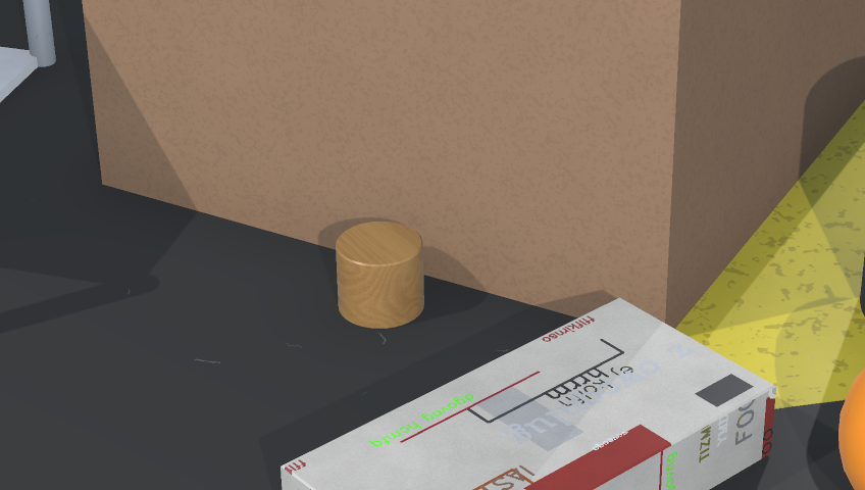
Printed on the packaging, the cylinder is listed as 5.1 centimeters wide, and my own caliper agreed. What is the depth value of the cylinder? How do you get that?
Actual size = 5.1 cm (from the question)
Edge pixels: (336, 276), (423, 274)
Apparent size = sqrt((423 - 336)^2 + (276 - 274)^2) = 87 px
Focal length ≈ 2100 px
Depth = focal length * actual size / apparent size = 2100 * 5.1 / 87 = 123.1 cm
